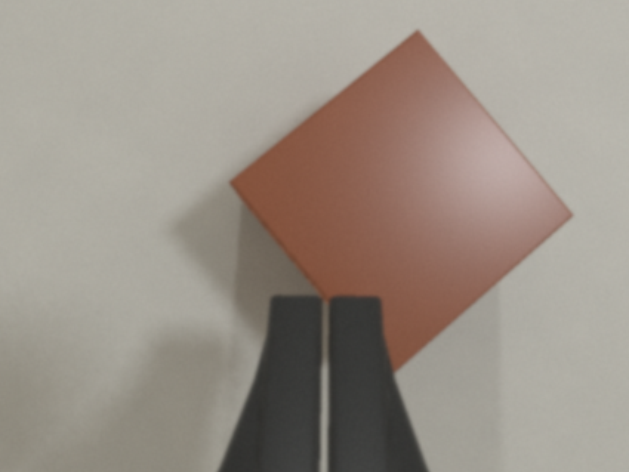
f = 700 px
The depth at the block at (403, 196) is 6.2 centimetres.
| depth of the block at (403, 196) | 6.2 centimetres |
